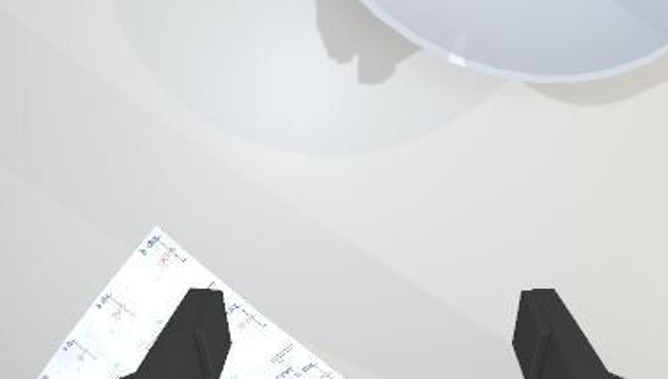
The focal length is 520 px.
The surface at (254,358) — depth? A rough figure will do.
30 cm.
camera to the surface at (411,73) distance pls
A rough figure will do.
22 cm.
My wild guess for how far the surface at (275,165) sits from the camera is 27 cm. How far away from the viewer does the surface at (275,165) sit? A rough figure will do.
25 cm.
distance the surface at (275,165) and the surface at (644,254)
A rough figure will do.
20 cm.
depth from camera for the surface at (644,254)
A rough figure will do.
25 cm.
